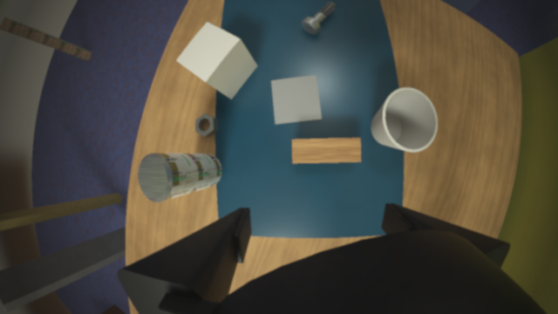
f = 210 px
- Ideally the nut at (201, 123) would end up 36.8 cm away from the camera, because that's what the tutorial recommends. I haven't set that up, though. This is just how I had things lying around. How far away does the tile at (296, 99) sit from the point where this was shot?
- Roughly 30 cm from the viewpoint.
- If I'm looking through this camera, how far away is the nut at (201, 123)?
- Somewhere near 31.8 cm.
